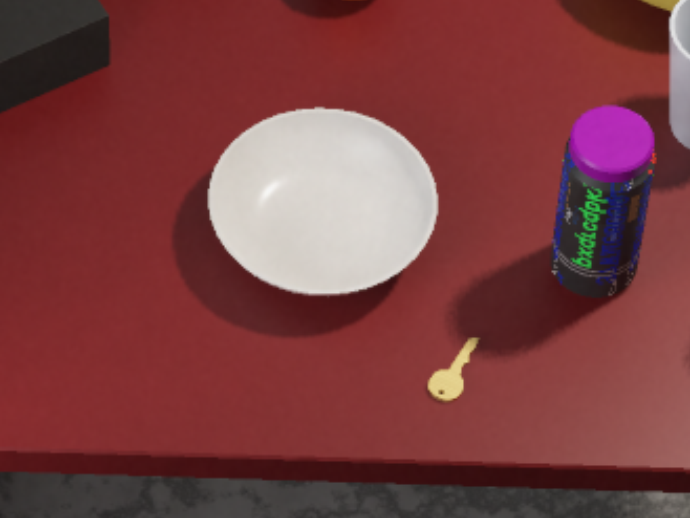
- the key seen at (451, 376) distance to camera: 2.8 meters
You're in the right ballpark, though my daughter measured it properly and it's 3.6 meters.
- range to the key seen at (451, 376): 3.6 meters
